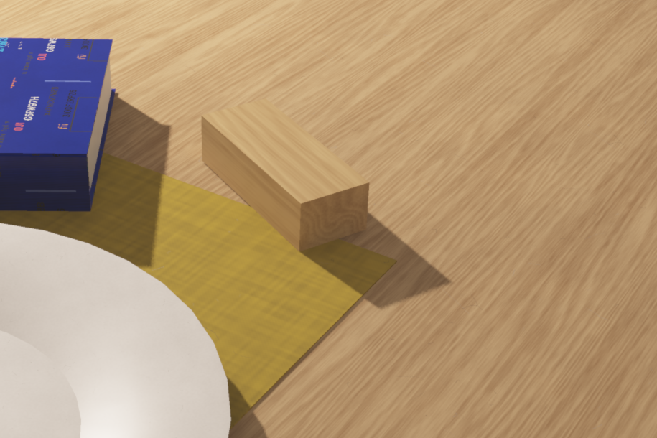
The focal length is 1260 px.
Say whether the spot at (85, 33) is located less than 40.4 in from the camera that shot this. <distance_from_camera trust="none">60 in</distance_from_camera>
Yep
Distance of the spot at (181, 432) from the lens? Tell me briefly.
In camera coordinates, the spot at (181, 432) has a depth of 16.8 in.
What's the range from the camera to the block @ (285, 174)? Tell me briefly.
The block @ (285, 174) is at a depth of 21.6 in.
